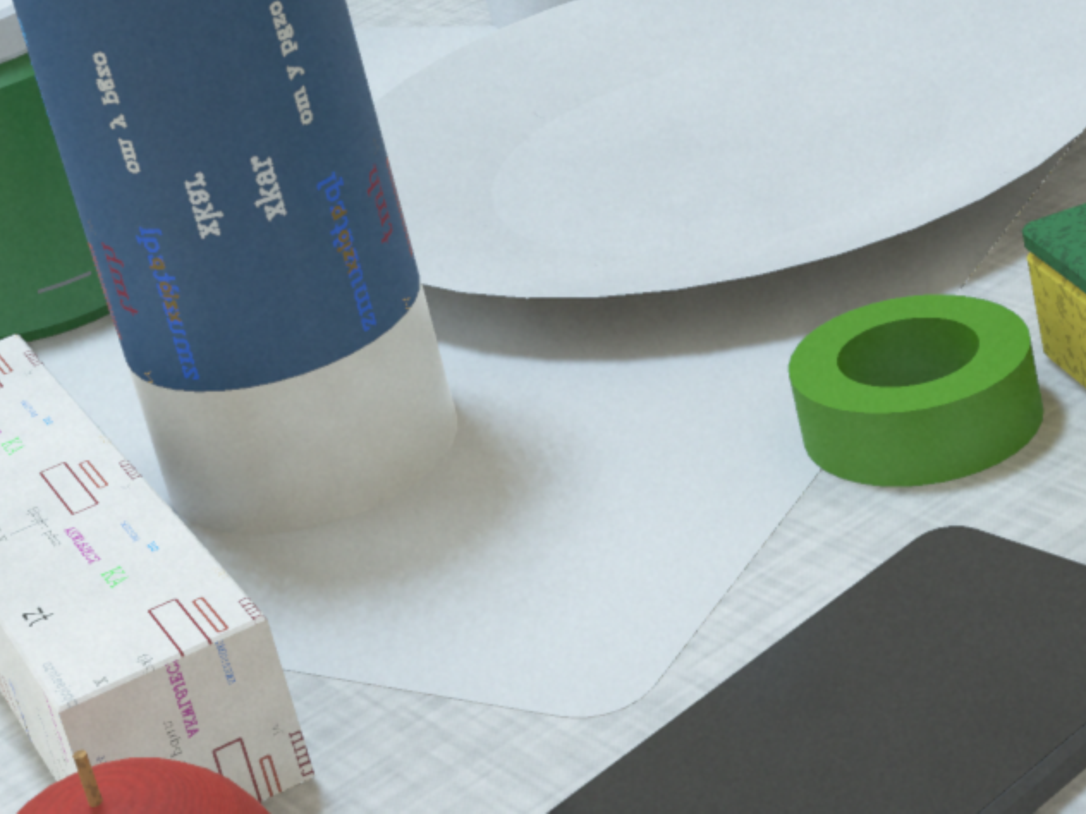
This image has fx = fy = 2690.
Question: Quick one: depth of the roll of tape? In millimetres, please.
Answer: 586 mm.

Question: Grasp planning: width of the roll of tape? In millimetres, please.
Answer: 52 mm.

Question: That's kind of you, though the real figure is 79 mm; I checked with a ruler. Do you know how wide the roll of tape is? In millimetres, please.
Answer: 79 mm.

